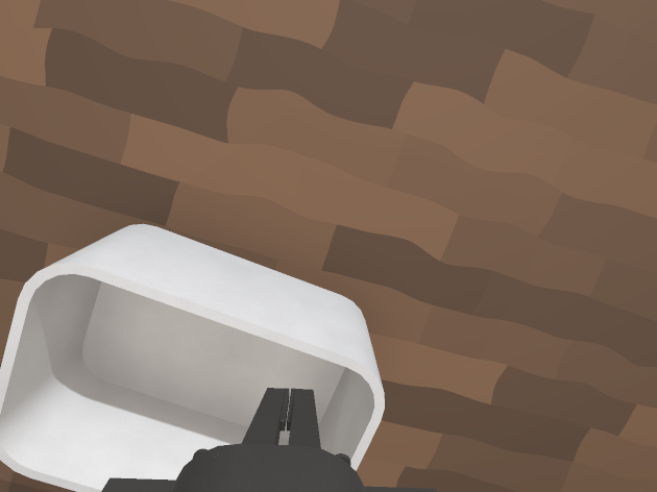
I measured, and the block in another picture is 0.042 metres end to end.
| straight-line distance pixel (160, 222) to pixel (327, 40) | 0.146 metres |
